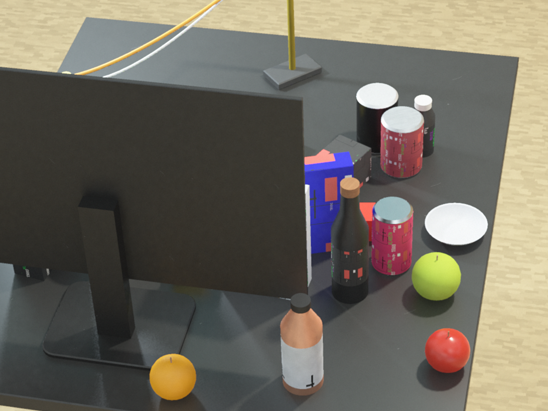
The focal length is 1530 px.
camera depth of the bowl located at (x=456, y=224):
261cm
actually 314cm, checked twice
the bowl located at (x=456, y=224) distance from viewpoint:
314cm
